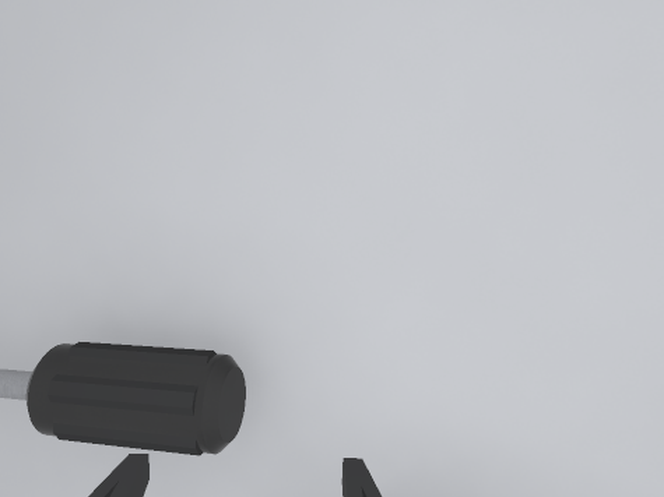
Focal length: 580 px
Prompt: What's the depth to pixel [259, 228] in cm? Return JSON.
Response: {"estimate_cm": 16}

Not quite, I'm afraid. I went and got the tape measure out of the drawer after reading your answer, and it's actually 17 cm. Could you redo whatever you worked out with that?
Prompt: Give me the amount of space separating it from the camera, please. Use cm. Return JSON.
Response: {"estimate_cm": 17}

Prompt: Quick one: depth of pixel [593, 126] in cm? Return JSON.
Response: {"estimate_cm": 14.8}

